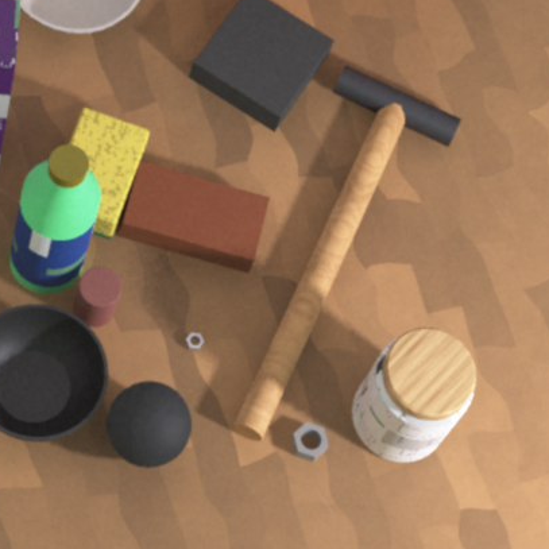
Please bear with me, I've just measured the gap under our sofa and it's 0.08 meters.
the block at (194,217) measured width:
0.06 meters
